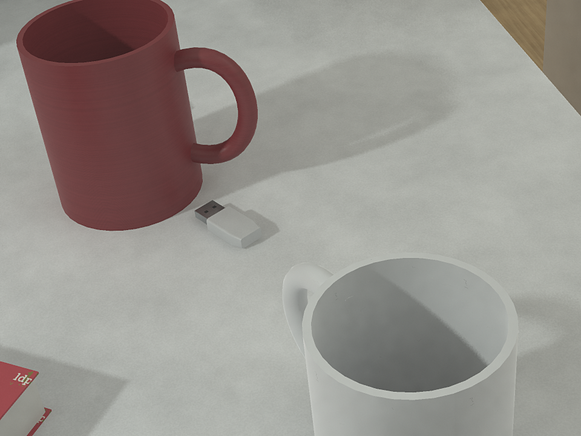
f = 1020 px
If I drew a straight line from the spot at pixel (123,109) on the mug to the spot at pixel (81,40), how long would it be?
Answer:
around 7.3 cm
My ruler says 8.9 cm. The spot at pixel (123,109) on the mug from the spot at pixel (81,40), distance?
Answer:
8.9 cm
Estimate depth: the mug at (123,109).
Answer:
around 58.3 cm
